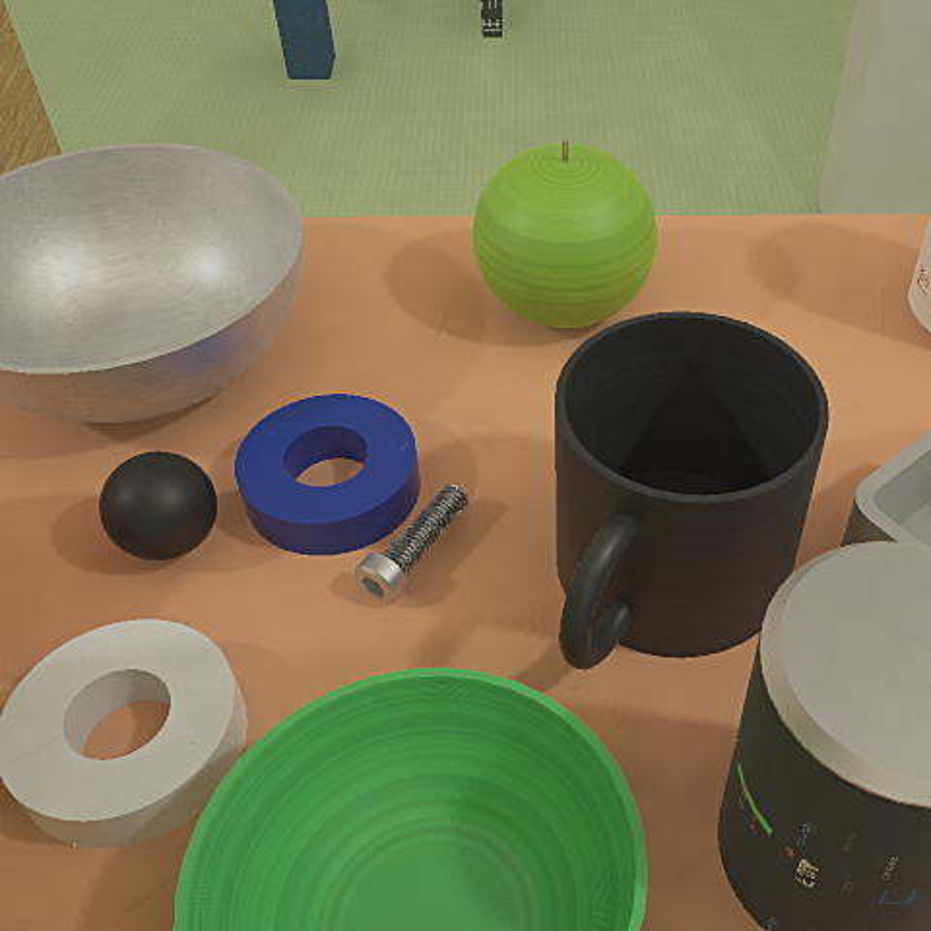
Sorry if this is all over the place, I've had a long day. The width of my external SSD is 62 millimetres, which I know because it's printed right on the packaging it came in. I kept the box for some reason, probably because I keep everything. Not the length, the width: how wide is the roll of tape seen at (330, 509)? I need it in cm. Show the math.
Depth ≈ 41.4 cm
Edges: (244, 496), (415, 453)
Size in pixels = √((415 - 244)² + (496 - 453)²) = 176 px
Focal length ≈ 1100 px
Physical size = depth × size in pixels / focal length = 41.4 × 176 / 1100 = 6.6 cm
